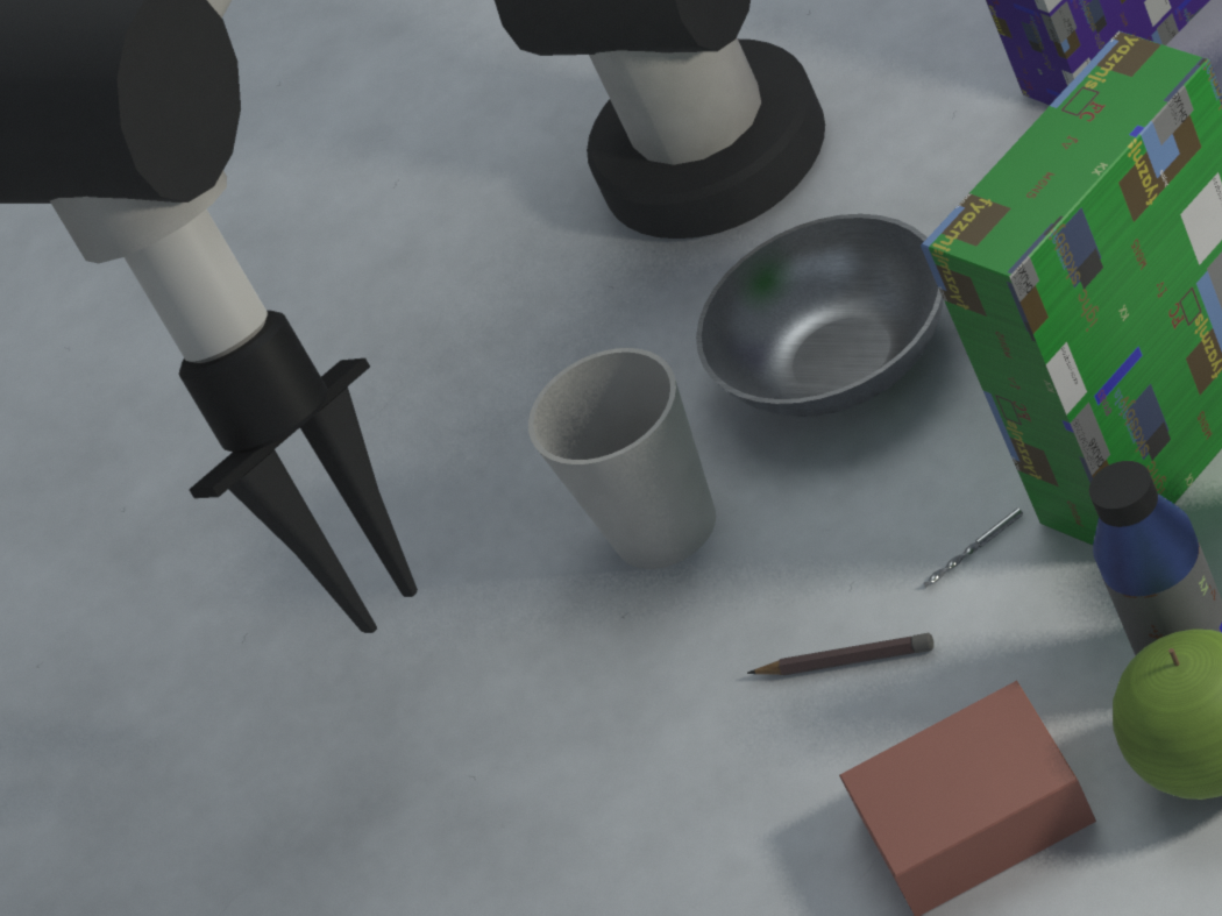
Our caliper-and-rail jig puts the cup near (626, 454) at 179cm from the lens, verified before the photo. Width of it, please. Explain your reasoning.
Distance from the camera ≈ 179.0 cm (your figure)
Endpoints: (562, 481), (694, 440)
Size in the image = sqrt((694 - 562)^2 + (481 - 440)^2) = 138 px
Focal length ≈ 4390 px
Physical size = distance from the camera * size in the image / focal length = 179.0 * 138 / 4390 = 5.6 cm
